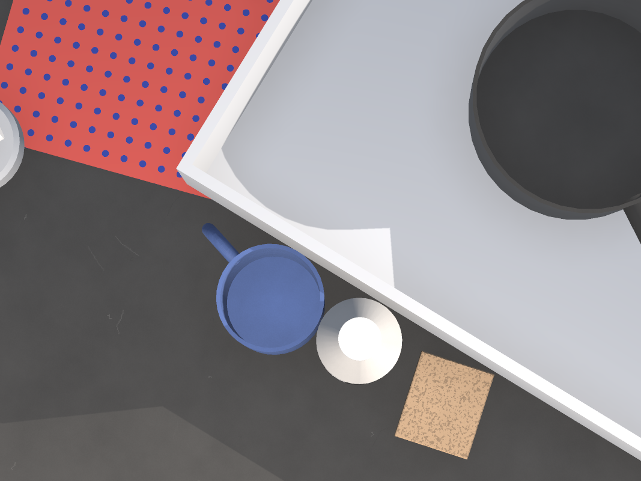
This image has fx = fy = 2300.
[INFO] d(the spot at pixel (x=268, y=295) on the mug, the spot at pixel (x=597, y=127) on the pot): 0.3 m
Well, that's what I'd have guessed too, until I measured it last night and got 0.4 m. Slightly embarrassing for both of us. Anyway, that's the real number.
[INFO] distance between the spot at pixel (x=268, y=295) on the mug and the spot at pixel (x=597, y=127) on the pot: 0.4 m
